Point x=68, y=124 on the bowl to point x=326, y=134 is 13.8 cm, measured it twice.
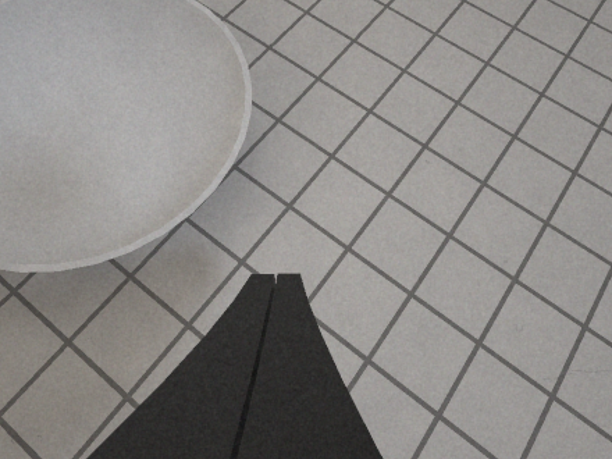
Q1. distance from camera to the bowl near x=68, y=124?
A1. It's 19.4 cm away.

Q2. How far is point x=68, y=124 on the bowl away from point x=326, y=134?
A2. Using the given value, 13.8 cm.

